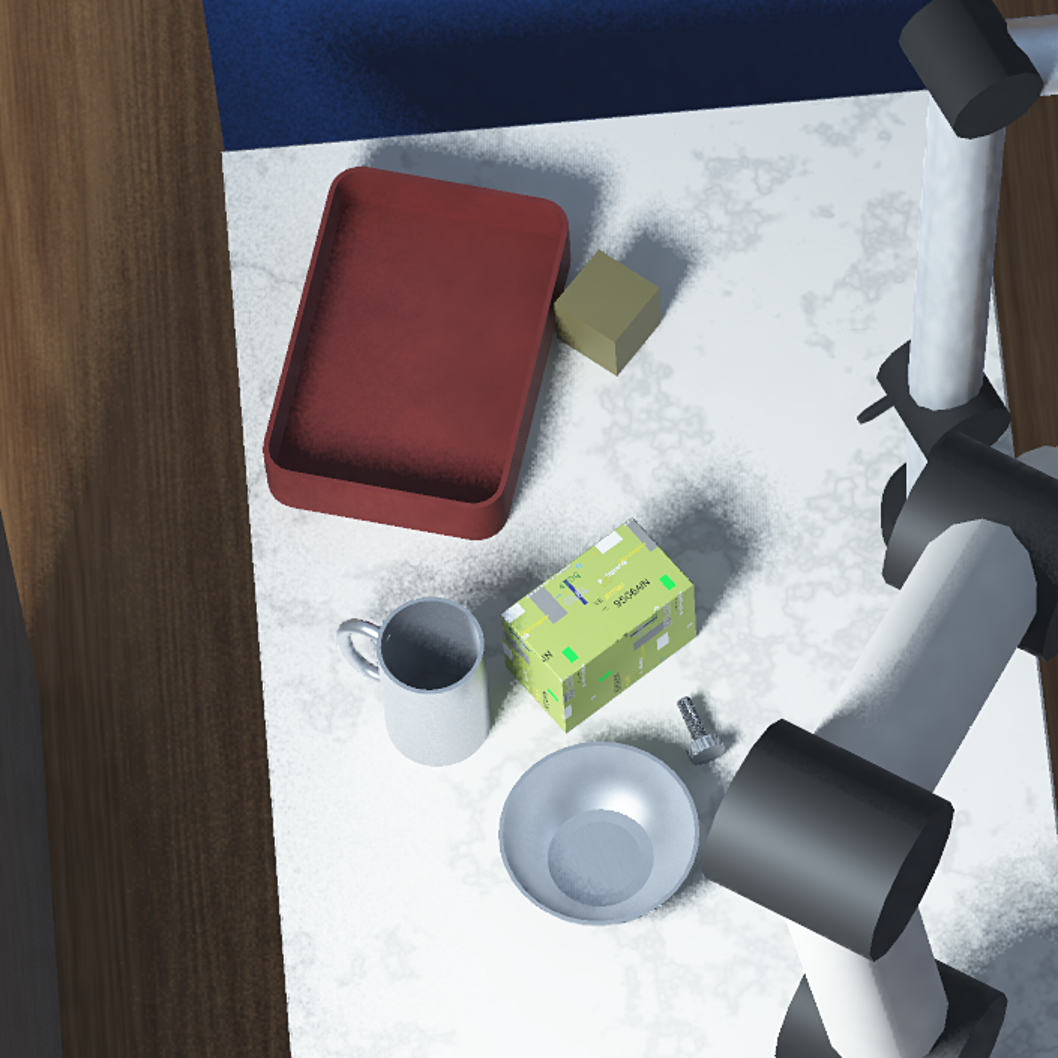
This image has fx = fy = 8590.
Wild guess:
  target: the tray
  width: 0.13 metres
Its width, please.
0.18 metres.
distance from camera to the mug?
5.67 metres.
